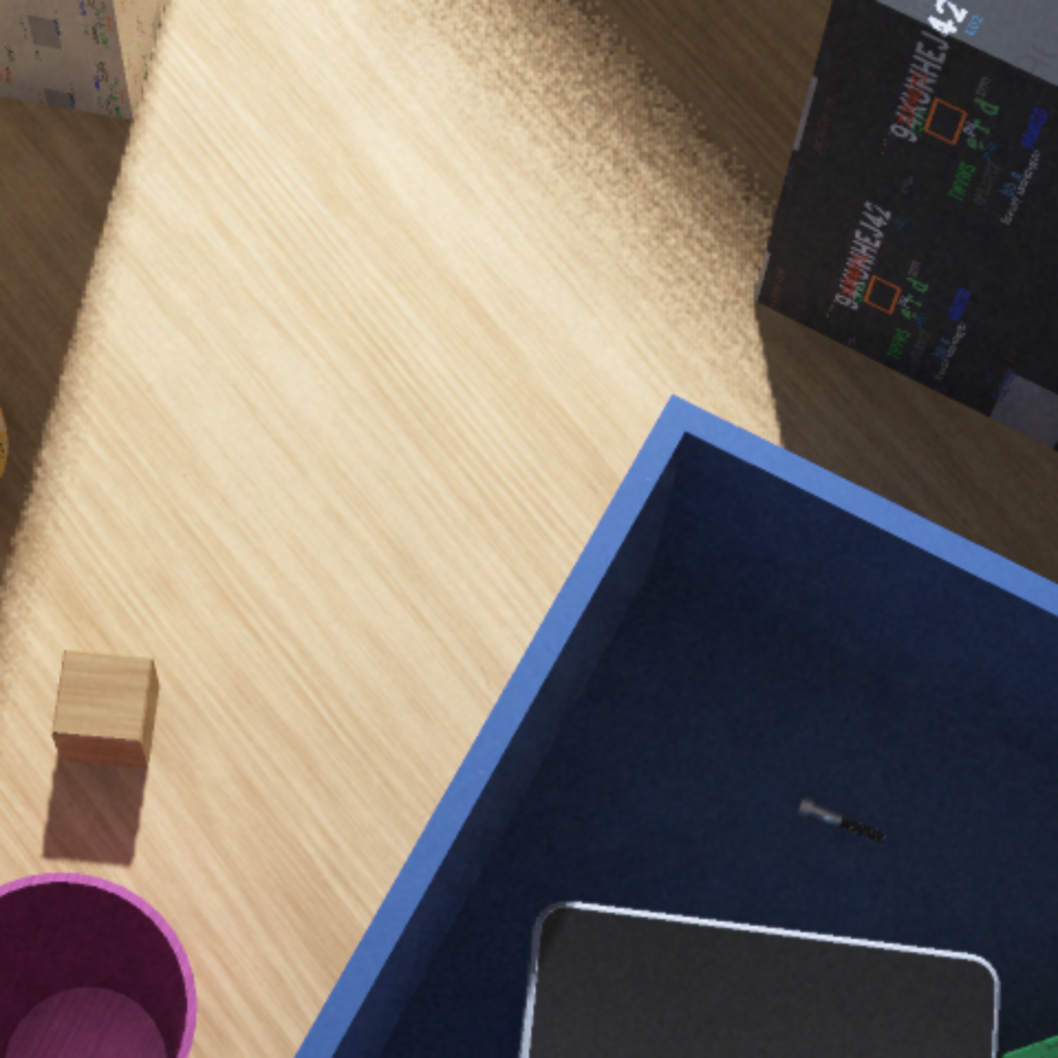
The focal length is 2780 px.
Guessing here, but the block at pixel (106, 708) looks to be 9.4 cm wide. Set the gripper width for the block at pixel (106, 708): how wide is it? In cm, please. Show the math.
Depth: about 93.4 cm
Opposite edges: (56, 703), (155, 713)
Span in pixels = sqrt((155 - 56)^2 + (713 - 703)^2) = 100 px
Real span = depth * span in pixels / focal length = 93.4 * 100 / 2780 = 3.4 cm
